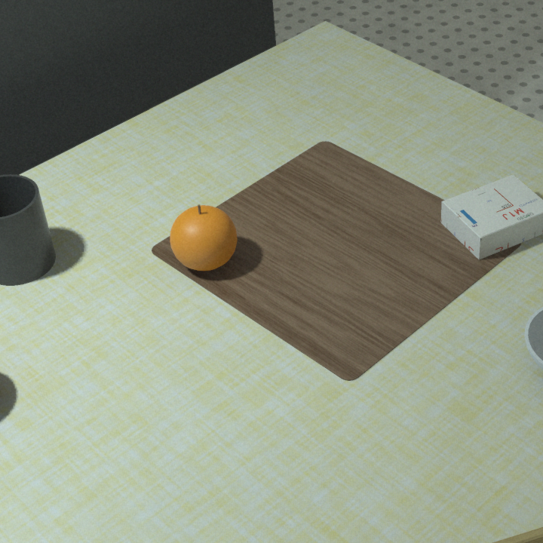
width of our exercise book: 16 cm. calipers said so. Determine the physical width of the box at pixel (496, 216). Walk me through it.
Depth ~ 109.1 cm
Edge pixels: (453, 233), (540, 198)
Size in pixels = sqrt((540 - 453)**2 + (233 - 198)**2) = 94 px
Focal length ~ 1100 px
Actual size = depth * size in pixels / focal length = 109.1 * 94 / 1100 = 9.3 cm
